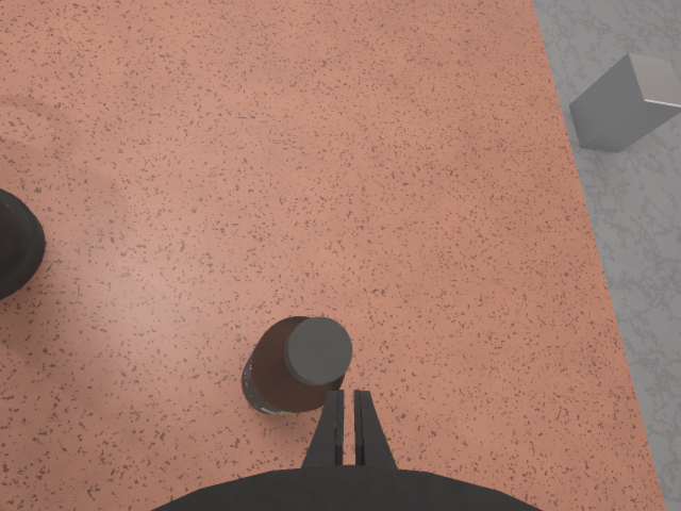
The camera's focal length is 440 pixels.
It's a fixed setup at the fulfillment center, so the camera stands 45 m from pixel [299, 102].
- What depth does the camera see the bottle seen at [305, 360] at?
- about 19.7cm
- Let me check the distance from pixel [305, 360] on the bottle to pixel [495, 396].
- about 26.5cm
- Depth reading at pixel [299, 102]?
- It looks closer to 45cm, so I'd double-check that 45 m.
